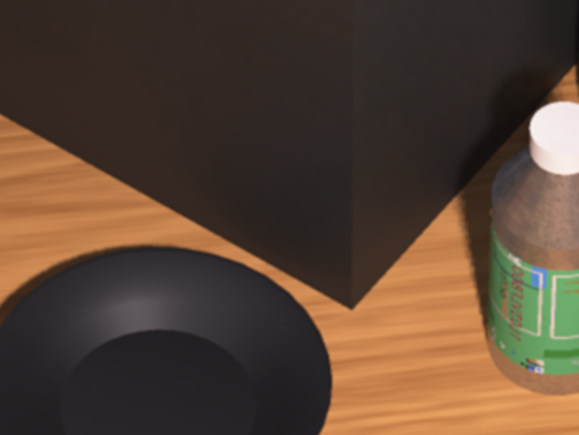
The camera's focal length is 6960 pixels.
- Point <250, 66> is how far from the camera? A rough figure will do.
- 3.1 m
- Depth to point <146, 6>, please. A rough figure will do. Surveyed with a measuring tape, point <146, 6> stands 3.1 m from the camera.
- 3.1 m
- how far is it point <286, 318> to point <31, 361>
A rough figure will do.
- 0.1 m
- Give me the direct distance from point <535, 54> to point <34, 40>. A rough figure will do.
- 0.2 m
